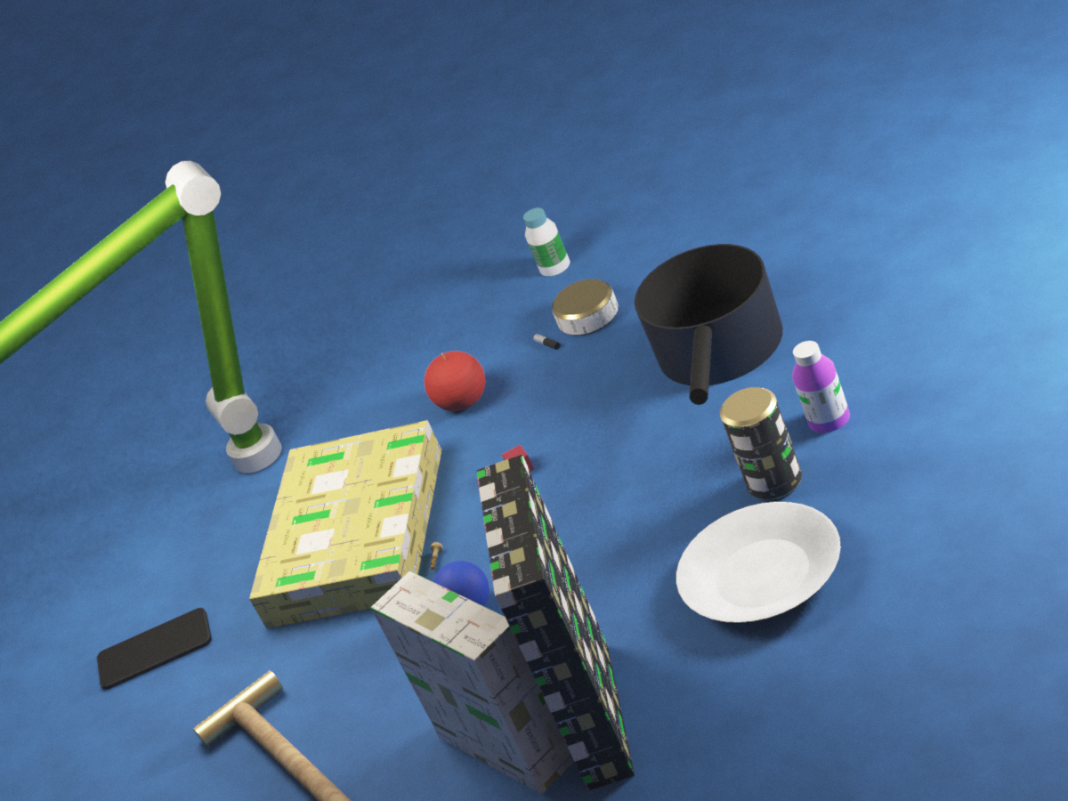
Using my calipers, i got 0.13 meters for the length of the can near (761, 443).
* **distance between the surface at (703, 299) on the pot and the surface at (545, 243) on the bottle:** 0.27 meters
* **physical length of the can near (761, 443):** 0.13 meters
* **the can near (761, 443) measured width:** 0.06 meters
